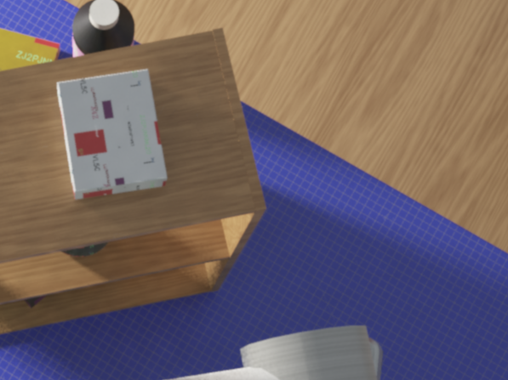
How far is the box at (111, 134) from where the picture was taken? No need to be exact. 101 centimetres
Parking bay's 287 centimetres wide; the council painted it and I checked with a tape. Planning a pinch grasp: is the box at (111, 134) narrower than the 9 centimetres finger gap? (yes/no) Yes
